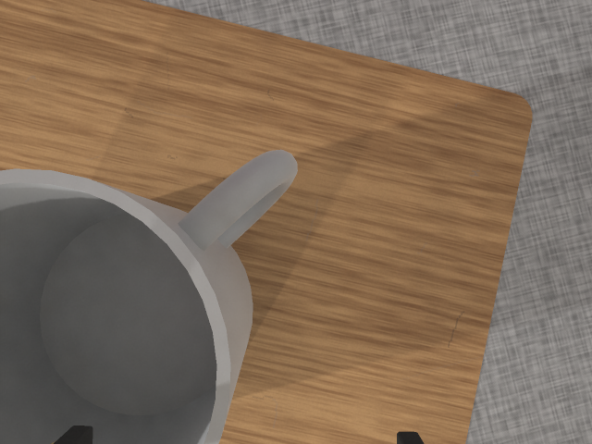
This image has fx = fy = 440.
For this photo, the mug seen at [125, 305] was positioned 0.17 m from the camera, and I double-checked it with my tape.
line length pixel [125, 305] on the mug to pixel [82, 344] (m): 0.02
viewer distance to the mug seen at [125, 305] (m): 0.17
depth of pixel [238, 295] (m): 0.13
